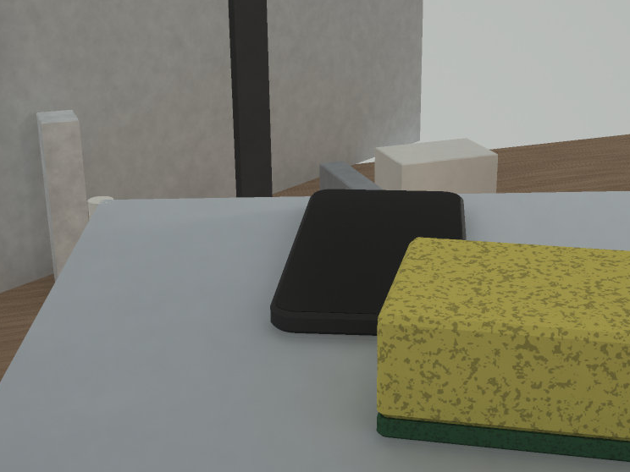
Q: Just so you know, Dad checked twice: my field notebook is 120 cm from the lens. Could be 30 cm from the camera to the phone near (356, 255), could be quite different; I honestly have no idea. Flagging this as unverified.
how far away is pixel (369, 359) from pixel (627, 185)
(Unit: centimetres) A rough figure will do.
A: 524 cm
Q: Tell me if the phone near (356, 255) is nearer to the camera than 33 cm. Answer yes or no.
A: no
